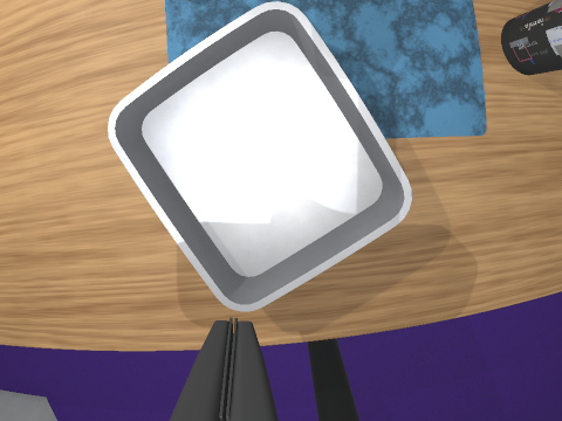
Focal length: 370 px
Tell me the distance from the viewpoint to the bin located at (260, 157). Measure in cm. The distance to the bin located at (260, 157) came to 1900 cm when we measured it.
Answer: About 32.5 cm, going by the photo. Is 1900 cm a typo?
